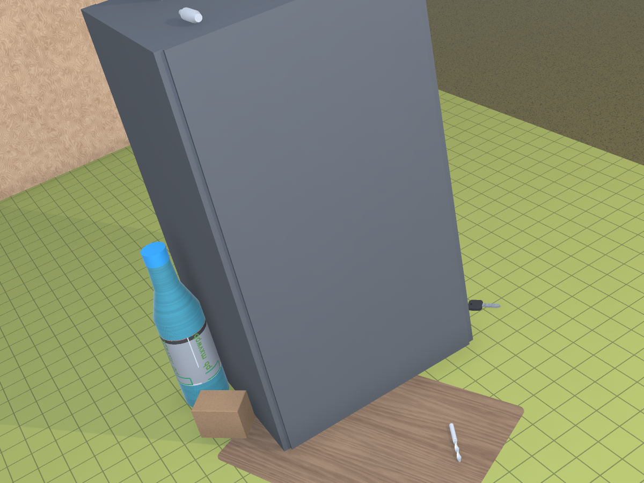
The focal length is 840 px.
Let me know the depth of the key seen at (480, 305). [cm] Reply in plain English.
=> Around 113.2 centimeters.
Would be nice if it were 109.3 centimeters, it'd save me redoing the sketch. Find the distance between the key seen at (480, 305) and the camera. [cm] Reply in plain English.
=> Depth: 113.2 centimeters.
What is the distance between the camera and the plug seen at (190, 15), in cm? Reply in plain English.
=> I'd say 76.1 centimeters.
